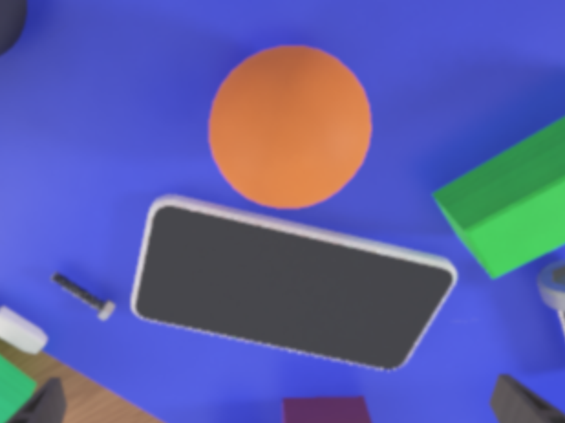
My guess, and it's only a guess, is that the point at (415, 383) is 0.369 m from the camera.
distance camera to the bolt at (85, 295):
0.223 m
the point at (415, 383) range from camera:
0.279 m
